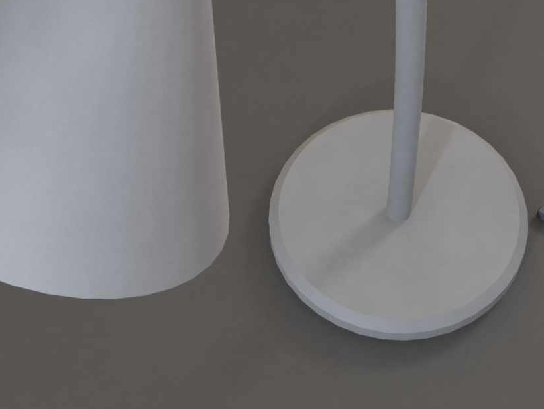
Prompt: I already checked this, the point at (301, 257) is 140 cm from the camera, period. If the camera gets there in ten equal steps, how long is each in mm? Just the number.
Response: 140

